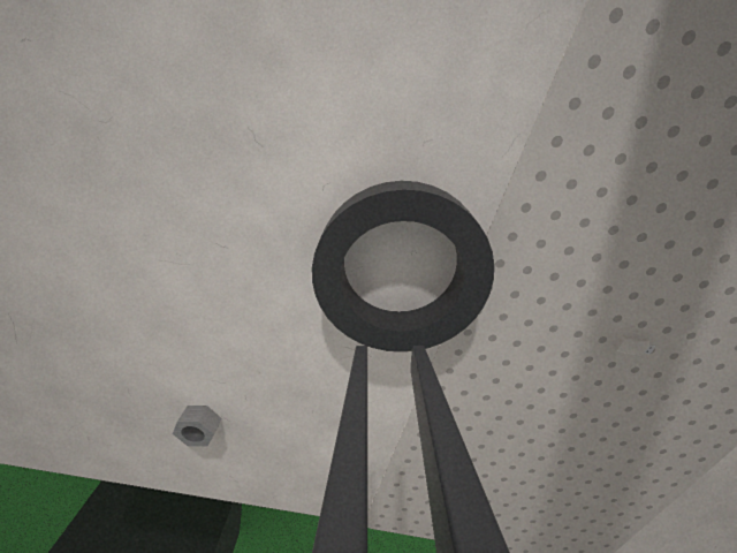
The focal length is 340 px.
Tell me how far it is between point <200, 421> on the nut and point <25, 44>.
272 mm
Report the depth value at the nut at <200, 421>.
288 mm
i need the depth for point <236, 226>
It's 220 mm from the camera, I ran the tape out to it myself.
220 mm
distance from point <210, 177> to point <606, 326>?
287 mm
